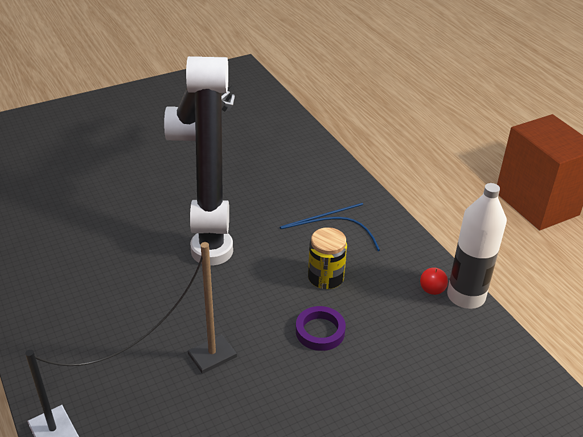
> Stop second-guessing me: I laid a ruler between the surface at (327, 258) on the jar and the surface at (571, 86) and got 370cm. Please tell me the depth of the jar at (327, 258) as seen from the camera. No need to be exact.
The camera is 229cm from the jar at (327, 258).
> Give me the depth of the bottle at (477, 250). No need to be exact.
Depth: 218cm.
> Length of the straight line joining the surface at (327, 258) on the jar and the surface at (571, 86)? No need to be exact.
Straight line: 370cm.
